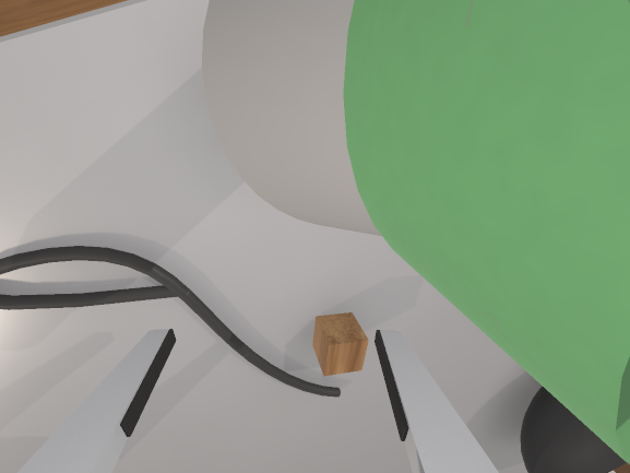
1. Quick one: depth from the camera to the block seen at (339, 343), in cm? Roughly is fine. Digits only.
18
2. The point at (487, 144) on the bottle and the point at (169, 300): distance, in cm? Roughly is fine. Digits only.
18
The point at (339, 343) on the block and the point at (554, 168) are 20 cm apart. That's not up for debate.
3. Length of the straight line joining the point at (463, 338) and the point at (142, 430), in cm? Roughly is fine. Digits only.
28
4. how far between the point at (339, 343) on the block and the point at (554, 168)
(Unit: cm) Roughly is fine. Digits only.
20
